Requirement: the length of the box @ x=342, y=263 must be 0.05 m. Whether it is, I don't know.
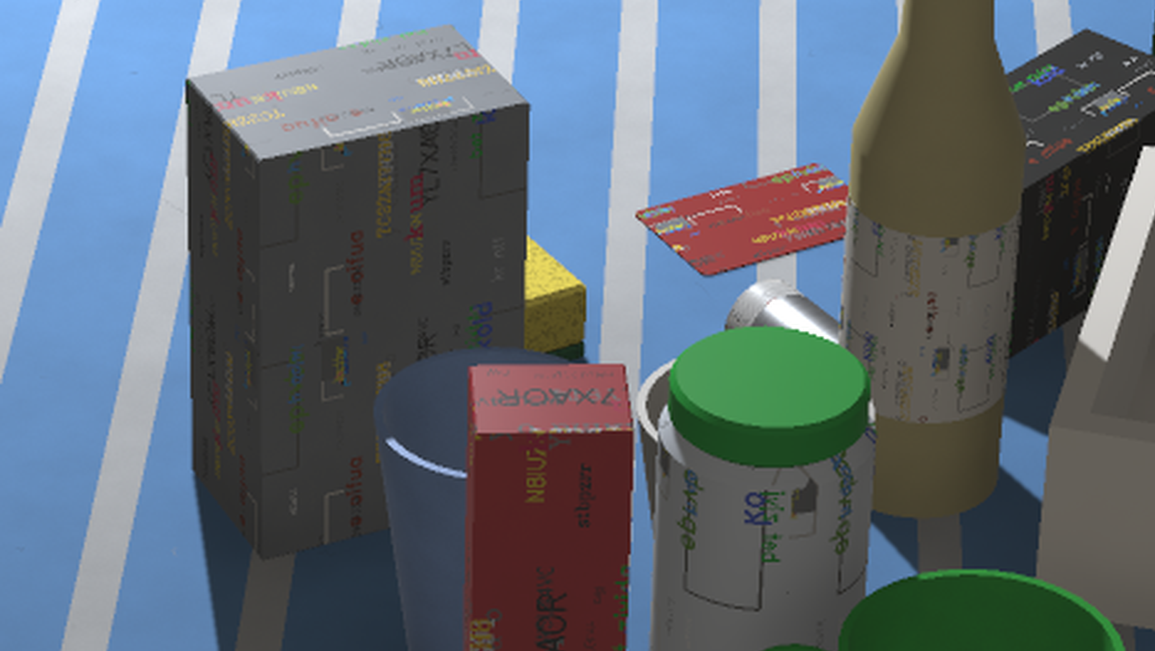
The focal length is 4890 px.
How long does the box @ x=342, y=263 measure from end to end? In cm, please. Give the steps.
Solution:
Distance from the camera ≈ 168.2 cm
Endpoints: (356, 44), (364, 532)
Size in pixels = sqrt((364 - 356)^2 + (532 - 44)^2) = 488 px
Physical size = distance from the camera * size in pixels / focal length = 168.2 * 488 / 4890 = 16.8 cm
